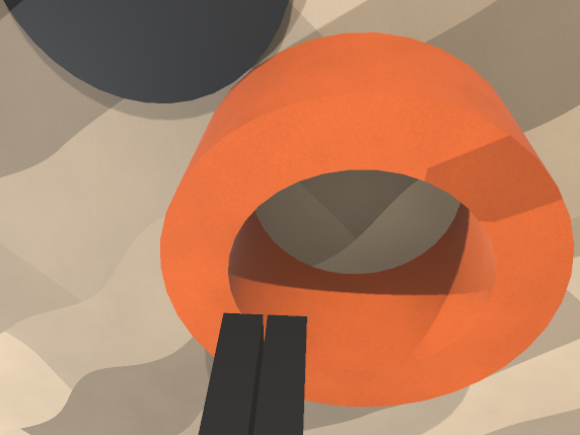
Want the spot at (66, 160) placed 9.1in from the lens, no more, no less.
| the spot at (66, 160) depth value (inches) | 7.6 |
